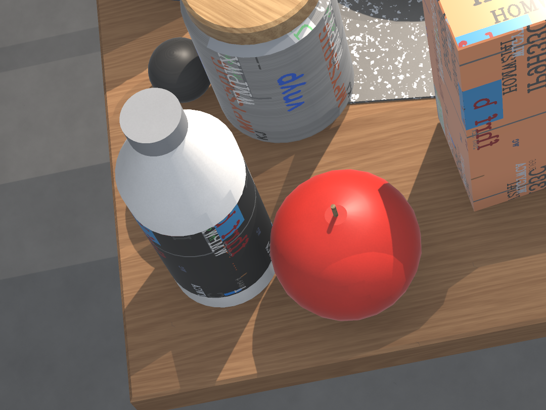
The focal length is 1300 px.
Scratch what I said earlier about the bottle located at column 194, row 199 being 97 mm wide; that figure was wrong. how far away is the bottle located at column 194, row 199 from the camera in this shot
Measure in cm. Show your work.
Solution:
Actual span: about 6.3 cm
Edge pixels: (141, 228), (245, 163)
Span in the image = sqrt((245 - 141)^2 + (228 - 163)^2) = 123 px
Depth = focal length * actual span / span in the image = 1300 * 6.3 / 123 = 66.6 cm
